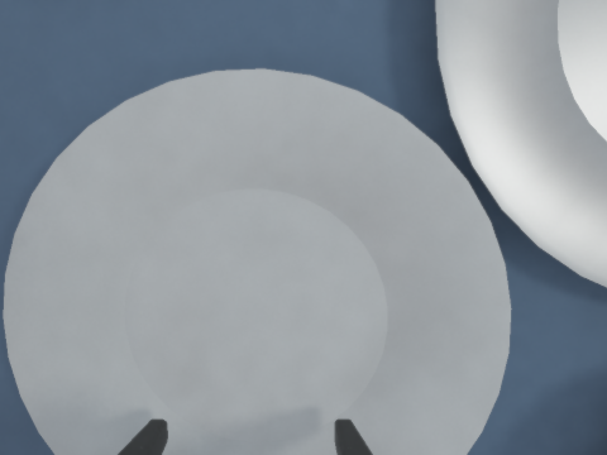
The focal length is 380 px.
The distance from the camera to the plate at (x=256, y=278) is 0.145 metres.
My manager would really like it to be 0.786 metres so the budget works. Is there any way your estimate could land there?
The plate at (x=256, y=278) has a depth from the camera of 0.145 metres.
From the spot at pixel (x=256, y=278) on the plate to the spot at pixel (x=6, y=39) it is 0.127 metres.
